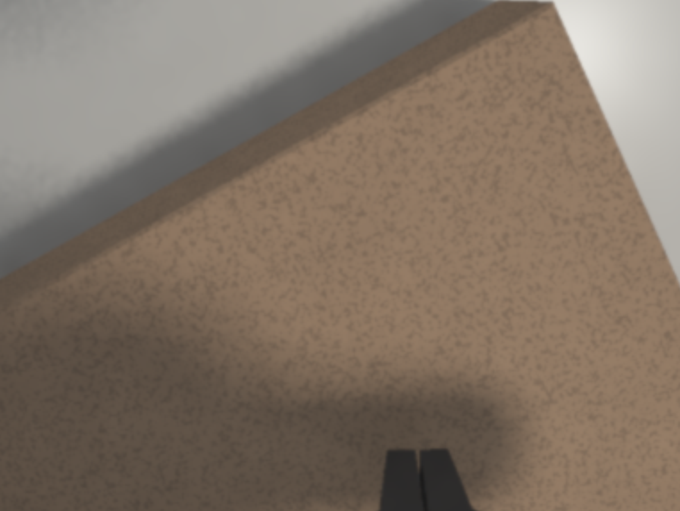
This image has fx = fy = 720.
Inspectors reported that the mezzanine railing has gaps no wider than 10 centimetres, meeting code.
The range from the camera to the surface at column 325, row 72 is 16 centimetres.
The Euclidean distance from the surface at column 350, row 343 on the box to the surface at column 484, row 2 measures 8 centimetres.
